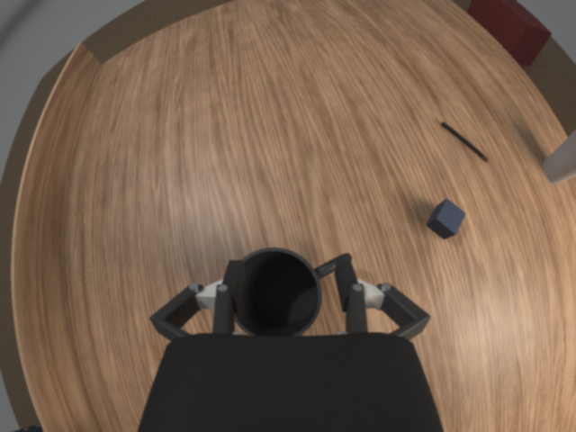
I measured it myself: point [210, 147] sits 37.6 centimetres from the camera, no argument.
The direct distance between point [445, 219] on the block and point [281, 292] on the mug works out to 23.1 centimetres.
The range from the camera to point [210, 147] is 37.6 centimetres.
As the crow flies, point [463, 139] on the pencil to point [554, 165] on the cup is 22.7 centimetres.
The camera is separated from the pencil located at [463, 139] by 31.9 centimetres.
